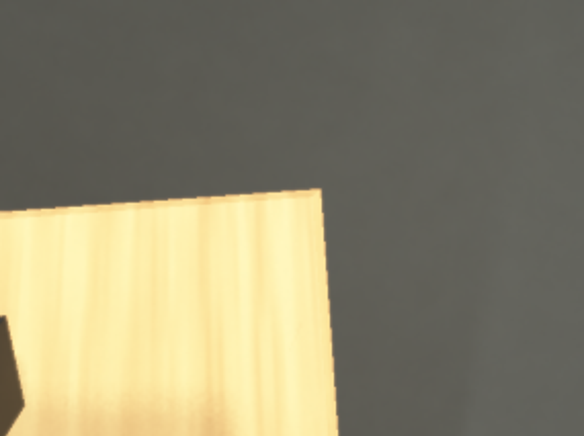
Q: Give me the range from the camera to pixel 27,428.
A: Pixel 27,428 sits 5.5 inches from the camera.
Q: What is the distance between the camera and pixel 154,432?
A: The scene depth at pixel 154,432 is 5.4 inches.
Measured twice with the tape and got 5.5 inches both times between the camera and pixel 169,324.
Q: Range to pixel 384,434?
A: Along the camera's viewing axis, pixel 384,434 is 31.9 inches out.
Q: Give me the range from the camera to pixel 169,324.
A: The camera sees pixel 169,324 at a depth of 5.5 inches.
